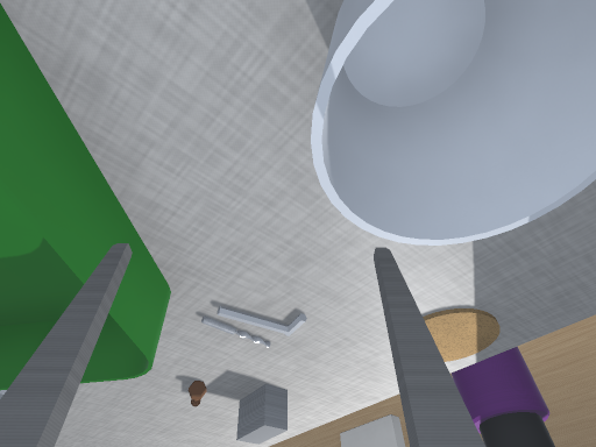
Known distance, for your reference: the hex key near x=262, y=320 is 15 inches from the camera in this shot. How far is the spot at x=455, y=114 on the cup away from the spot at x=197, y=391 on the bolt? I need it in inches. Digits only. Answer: 17
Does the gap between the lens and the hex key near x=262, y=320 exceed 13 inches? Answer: yes
